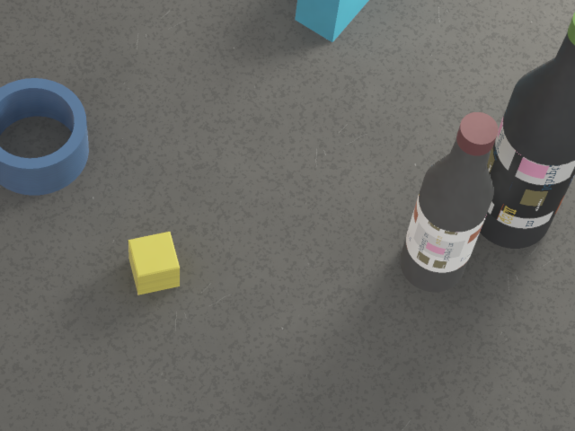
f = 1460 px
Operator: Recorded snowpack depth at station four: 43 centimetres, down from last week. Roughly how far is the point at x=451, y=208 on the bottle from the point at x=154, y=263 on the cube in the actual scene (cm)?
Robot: 26.8 cm.
